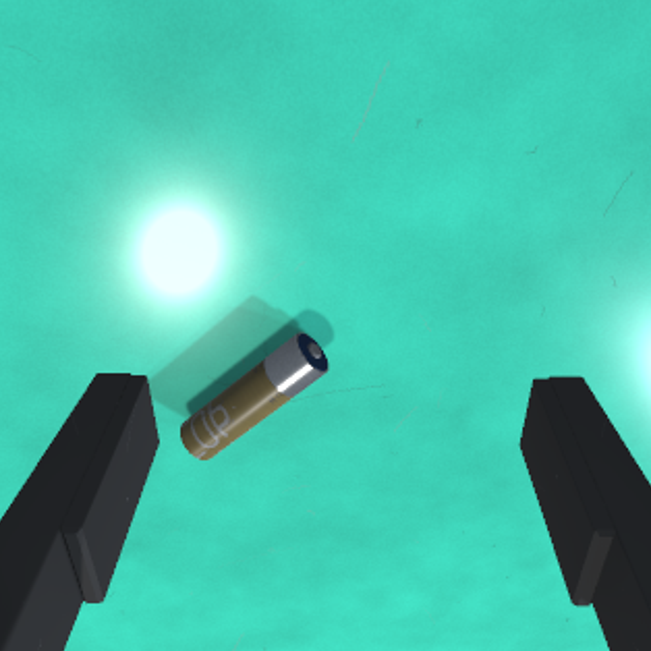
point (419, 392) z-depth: 20.5cm
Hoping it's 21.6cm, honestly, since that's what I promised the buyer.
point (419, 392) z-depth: 20.5cm
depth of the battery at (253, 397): 18.3cm
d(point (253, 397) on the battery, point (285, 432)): 3.3cm
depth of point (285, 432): 21.2cm
